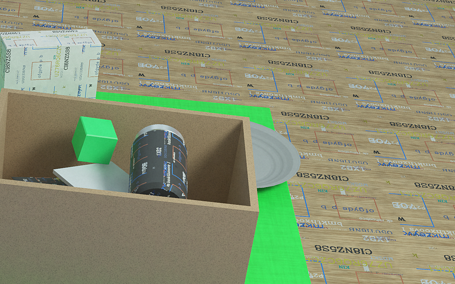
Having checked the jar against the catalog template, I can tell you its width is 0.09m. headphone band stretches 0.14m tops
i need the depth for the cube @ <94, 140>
The cube @ <94, 140> has a depth from the camera of 1.91m.
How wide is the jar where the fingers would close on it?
The true width of the jar is 0.09m.
